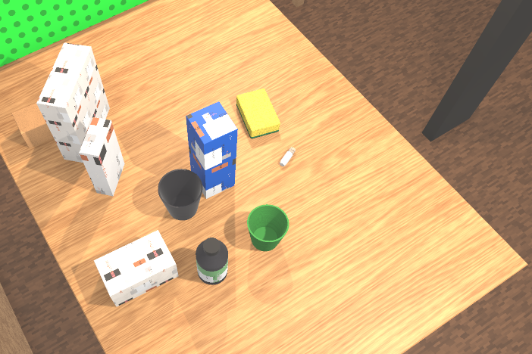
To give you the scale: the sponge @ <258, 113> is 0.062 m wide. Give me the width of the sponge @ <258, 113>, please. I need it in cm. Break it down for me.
Actual size = 6.2 cm, as given
There's nothing to calculate: the width is 6.2 cm.
